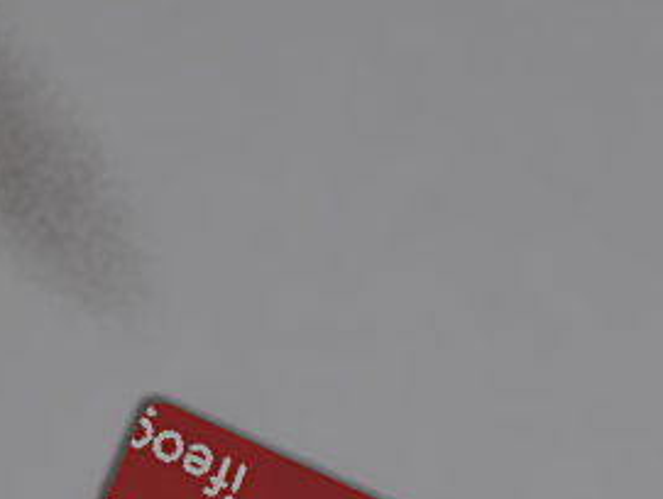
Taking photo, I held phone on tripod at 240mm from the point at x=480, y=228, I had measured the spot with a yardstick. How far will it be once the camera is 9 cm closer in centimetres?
15 cm

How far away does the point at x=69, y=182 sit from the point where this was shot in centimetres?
about 21.4 cm

